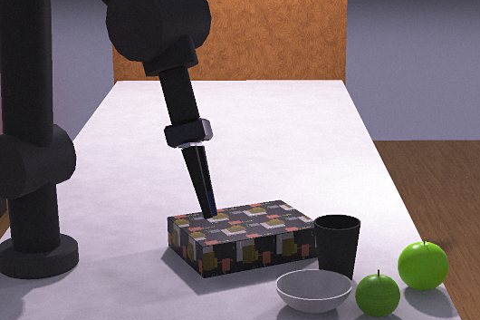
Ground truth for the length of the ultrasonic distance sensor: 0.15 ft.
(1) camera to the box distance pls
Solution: Roughly 5 ft.
